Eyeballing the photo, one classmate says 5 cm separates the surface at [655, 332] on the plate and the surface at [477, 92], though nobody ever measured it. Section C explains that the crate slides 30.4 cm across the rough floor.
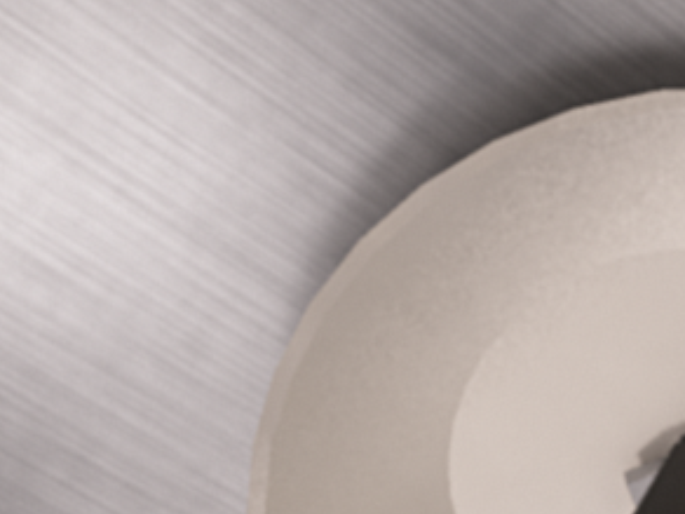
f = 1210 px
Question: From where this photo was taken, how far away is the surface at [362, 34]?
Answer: Maybe 20.8 cm.

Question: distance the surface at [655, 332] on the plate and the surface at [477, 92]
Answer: Close to 5.5 cm.

